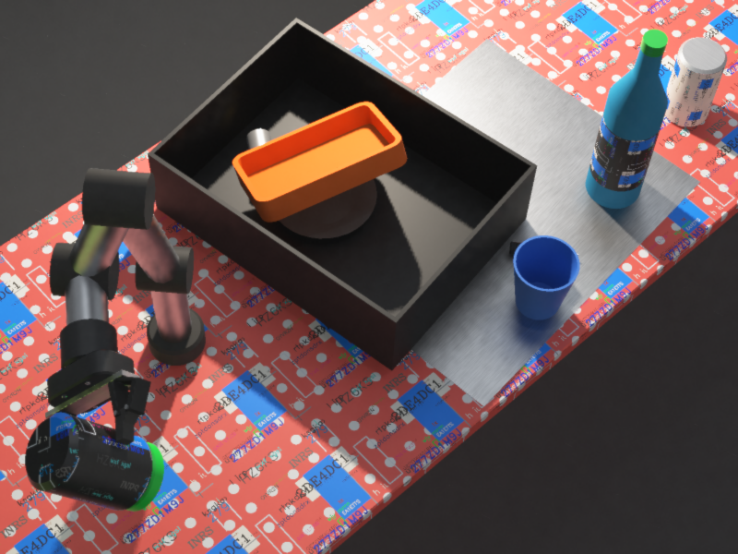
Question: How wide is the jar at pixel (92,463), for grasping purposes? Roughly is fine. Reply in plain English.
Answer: 7cm

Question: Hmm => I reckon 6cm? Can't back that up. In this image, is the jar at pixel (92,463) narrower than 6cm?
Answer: No

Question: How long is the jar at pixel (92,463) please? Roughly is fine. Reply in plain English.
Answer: About 13cm.

